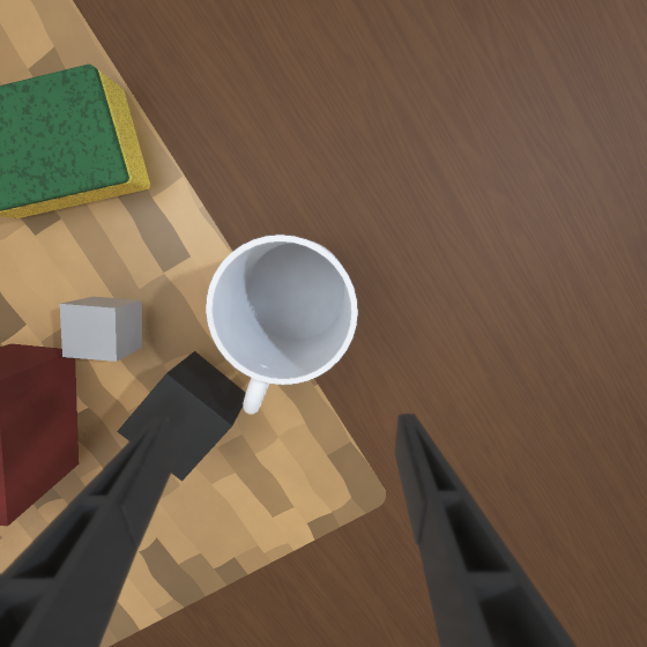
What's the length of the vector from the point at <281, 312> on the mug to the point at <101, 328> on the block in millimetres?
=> 122 millimeters
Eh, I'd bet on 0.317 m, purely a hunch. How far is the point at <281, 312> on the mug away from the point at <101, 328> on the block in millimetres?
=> 122 millimeters
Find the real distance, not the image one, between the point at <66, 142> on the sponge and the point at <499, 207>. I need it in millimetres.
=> 288 millimeters
